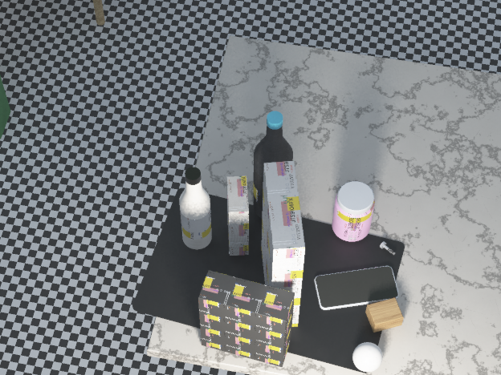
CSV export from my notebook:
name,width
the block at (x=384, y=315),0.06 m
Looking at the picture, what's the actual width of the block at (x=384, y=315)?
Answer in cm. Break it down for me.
Real size = 6.0 cm (as stated)
There's nothing to calculate: the width is 6.0 cm.
